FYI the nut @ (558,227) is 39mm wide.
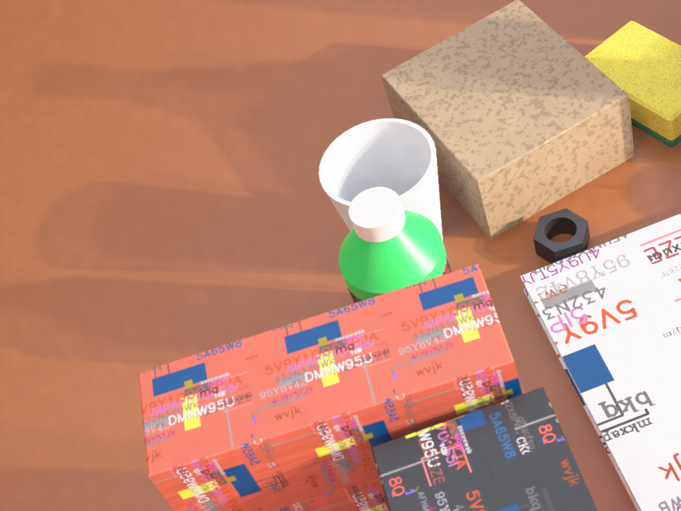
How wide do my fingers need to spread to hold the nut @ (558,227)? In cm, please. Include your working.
Physical size = 3.9 cm (from the question)
There's nothing to calculate: the width is 3.9 cm.
